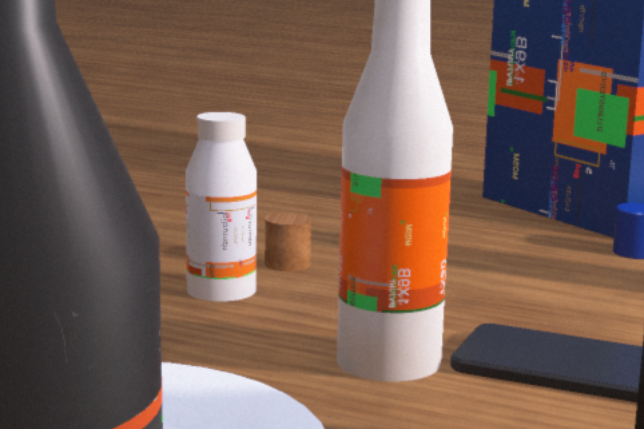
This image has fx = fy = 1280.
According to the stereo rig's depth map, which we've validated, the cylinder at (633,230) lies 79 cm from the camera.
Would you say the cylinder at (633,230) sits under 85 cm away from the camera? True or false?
True.

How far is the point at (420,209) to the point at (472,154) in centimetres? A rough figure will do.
About 51 cm.

